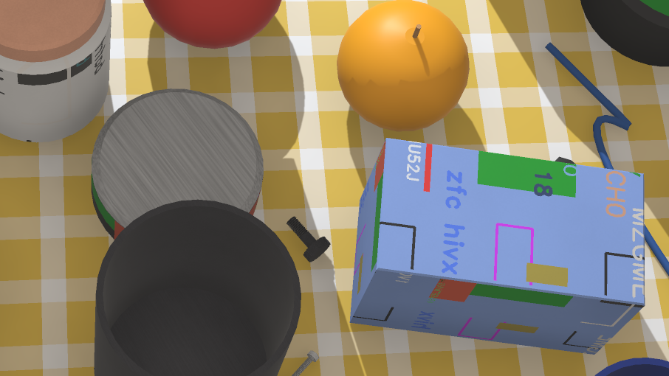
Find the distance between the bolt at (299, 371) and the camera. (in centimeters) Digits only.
74.8
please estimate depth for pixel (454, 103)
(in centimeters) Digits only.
78.3
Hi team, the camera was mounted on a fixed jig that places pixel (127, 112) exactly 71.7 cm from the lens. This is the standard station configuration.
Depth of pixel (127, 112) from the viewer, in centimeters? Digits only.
71.7
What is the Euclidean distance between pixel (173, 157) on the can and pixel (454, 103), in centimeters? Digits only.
14
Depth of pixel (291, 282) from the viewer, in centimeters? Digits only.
62.4
